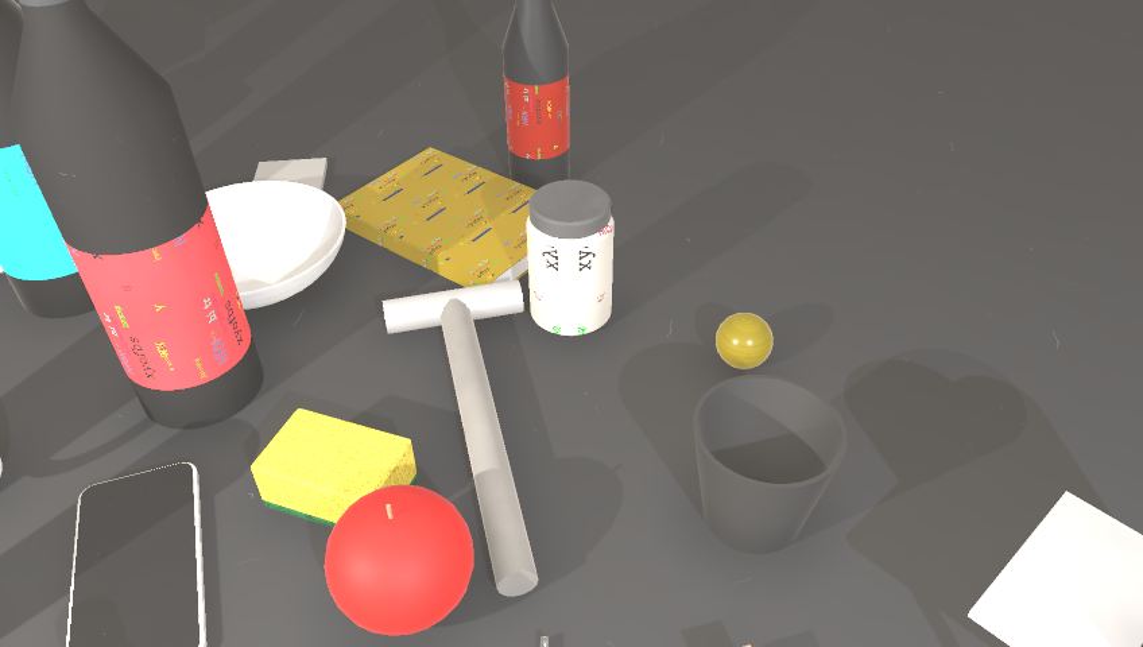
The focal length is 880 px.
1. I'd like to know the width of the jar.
~0.063 m
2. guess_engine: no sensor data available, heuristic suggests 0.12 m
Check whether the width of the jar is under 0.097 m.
yes
